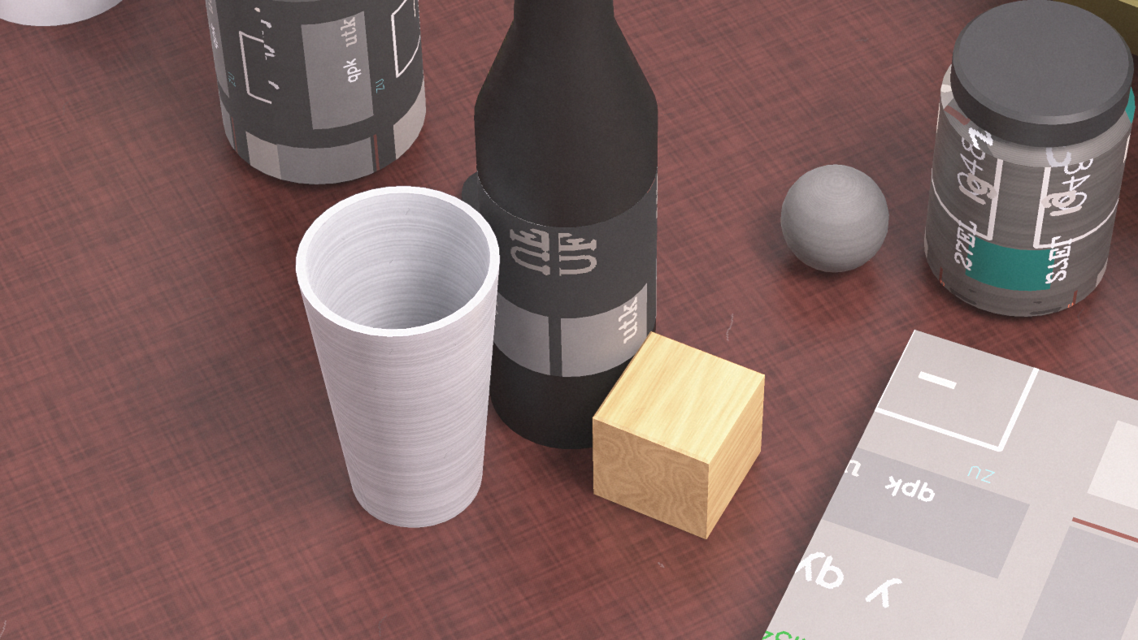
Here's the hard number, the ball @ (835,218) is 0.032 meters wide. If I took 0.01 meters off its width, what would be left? 0.022 meters
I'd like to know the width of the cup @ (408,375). 0.048 meters
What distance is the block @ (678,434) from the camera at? 0.815 meters
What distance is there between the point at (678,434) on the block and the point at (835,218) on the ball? 0.102 meters
